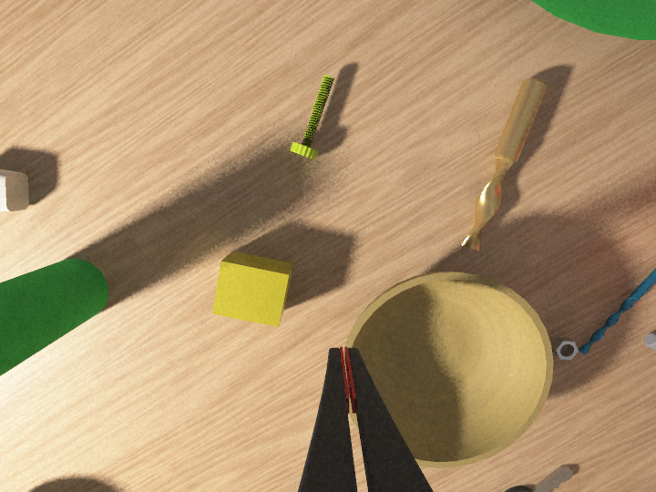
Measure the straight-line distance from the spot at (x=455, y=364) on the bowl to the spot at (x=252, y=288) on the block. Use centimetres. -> about 10.7 centimetres
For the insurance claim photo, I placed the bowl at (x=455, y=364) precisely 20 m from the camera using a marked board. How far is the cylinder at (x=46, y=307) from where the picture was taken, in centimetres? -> about 15.5 centimetres
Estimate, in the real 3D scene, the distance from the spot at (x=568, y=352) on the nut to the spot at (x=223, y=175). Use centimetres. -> about 18.9 centimetres
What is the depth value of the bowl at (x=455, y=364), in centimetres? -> I think there's been a mix-up: it looks like 20 centimetres, not 20 m.
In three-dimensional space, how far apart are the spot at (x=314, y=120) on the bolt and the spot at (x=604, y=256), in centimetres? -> about 15.1 centimetres
